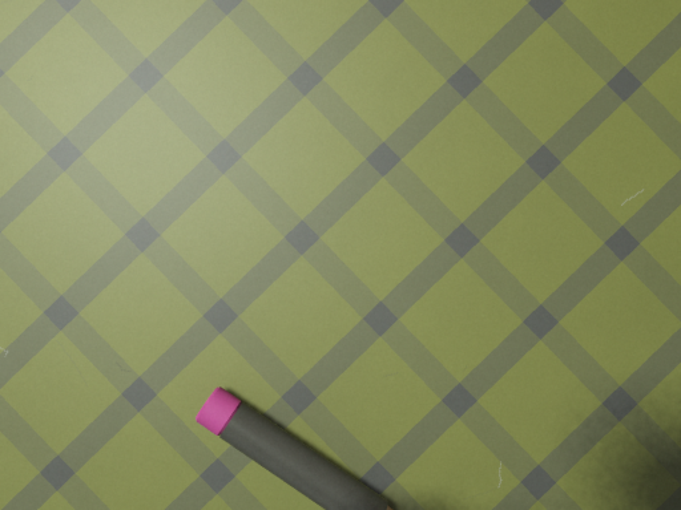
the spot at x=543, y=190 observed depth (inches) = 9.3
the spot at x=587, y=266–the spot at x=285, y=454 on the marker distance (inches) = 5.5
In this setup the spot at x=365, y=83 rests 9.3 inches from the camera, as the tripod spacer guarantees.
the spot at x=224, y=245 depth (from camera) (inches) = 9.3
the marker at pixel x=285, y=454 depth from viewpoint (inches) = 8.7
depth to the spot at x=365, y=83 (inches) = 9.3
